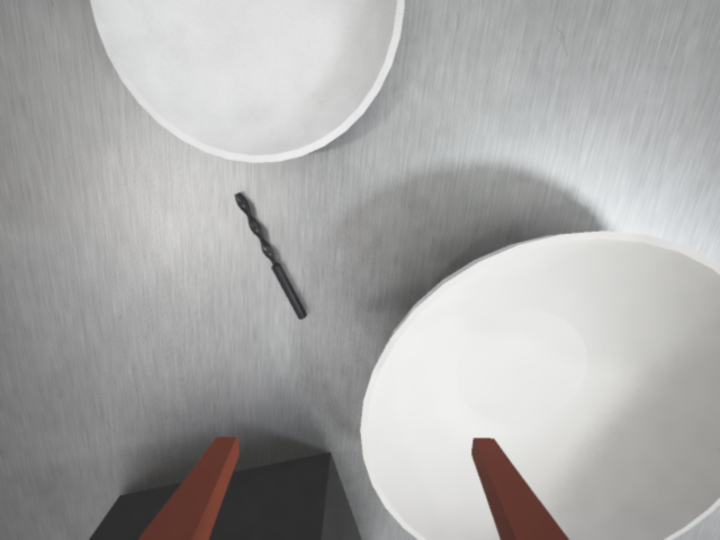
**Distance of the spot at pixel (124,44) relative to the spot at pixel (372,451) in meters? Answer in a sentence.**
From the spot at pixel (372,451) to the spot at pixel (124,44) it is 0.212 m.

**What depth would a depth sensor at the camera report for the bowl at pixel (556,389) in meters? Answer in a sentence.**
The distance between the lens and the bowl at pixel (556,389) is 0.229 m.

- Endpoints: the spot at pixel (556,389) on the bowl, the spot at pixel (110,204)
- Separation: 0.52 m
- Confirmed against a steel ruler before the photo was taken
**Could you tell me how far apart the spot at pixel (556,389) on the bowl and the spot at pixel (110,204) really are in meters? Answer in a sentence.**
Going straight from the spot at pixel (556,389) on the bowl to the spot at pixel (110,204) covers 0.52 m.

